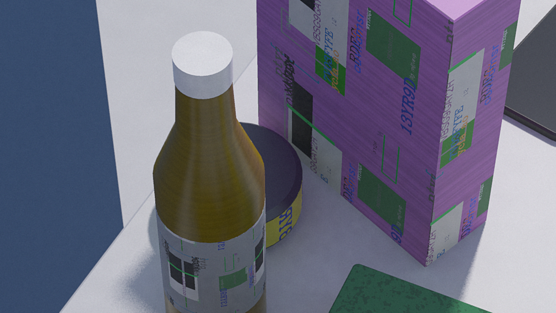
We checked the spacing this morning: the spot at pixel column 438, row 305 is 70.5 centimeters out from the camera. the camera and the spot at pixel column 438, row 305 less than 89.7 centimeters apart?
Yes.

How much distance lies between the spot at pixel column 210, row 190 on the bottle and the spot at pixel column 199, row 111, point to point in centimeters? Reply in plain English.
I get 3.9 centimeters.

